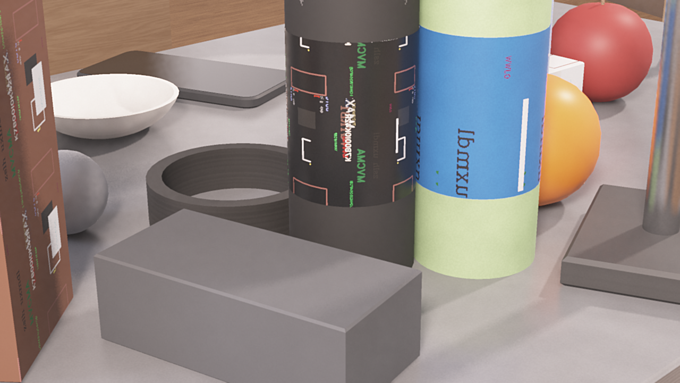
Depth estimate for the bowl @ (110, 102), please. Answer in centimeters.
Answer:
About 75.3 centimeters from the camera.
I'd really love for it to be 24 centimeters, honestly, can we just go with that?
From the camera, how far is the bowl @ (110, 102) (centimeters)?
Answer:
Close to 75.3 centimeters.
